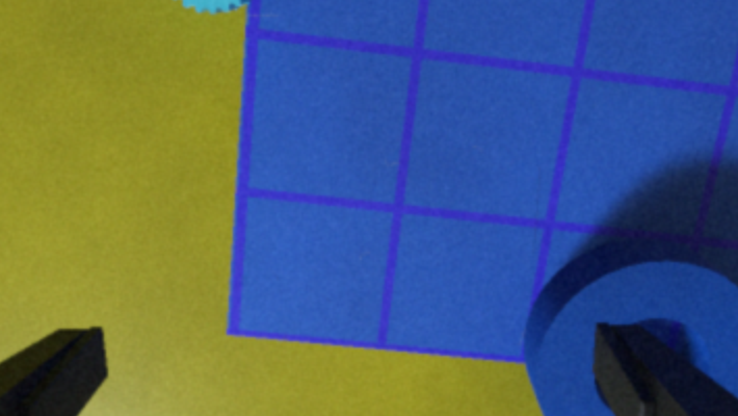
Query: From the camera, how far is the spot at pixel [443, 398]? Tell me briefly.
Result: Close to 23.8 centimetres.
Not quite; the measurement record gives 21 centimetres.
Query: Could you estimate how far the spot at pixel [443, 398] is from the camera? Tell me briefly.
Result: 21 centimetres, going by the figure you gave.
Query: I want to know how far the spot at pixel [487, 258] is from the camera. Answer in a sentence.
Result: That's 19.8 centimetres.
